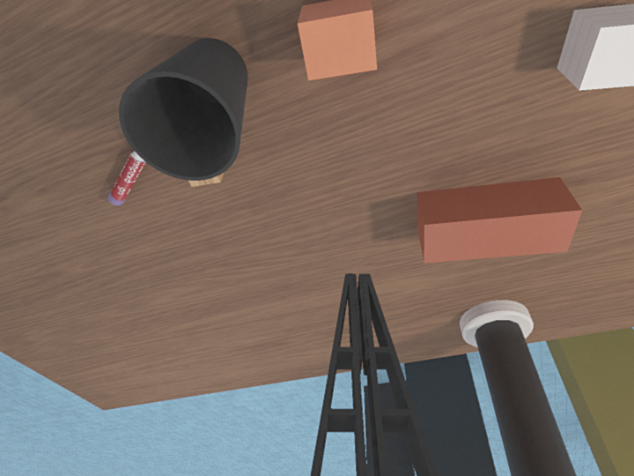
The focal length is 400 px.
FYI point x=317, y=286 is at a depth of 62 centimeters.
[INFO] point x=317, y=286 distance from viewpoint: 62 centimeters
